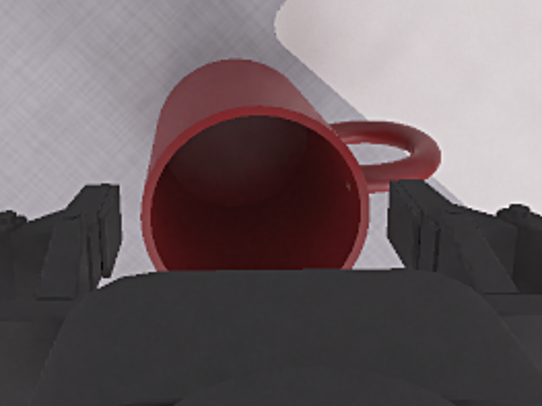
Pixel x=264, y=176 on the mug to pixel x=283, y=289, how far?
18.8cm
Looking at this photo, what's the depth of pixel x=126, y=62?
25.8cm
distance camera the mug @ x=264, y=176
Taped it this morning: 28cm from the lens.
28cm
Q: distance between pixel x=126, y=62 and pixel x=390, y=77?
11.9cm
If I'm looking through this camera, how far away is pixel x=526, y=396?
7.8cm
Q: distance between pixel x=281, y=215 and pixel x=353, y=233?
6.5cm
